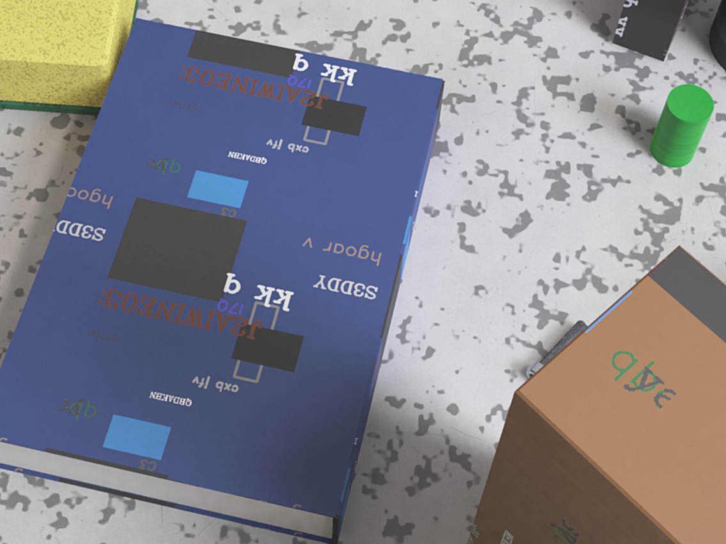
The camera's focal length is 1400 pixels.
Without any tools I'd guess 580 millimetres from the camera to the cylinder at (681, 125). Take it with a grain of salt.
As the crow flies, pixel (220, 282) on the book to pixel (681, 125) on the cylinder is 215 millimetres.
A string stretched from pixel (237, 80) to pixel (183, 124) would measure 33 millimetres.
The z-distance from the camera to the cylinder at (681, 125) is 614 millimetres.
